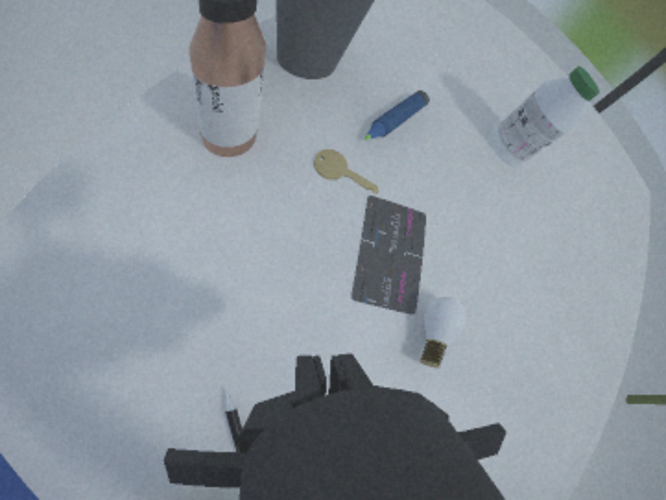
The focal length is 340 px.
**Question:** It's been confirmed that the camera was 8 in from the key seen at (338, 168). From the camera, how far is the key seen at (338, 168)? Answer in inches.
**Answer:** You said it's 8 in.

